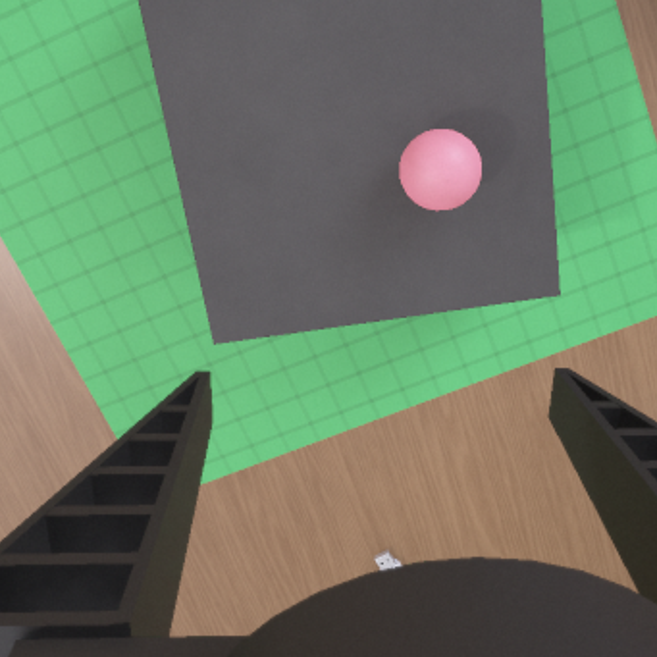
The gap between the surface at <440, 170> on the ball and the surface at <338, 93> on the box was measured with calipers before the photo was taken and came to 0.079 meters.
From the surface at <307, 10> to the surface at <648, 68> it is 0.265 meters.
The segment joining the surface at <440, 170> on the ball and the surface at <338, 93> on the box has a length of 0.079 meters.
